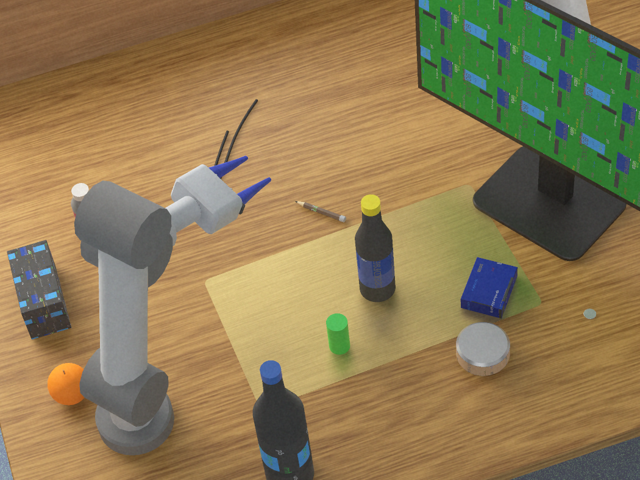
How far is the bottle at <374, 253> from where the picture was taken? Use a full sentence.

The distance from the camera to the bottle at <374, 253> is 2.53 m.

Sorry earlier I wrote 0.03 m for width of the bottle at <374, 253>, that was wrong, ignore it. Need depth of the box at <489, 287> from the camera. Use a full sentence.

The range from the camera to the box at <489, 287> is 2.59 m.

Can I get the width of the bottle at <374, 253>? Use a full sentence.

For the bottle at <374, 253>, the width is 0.06 m.

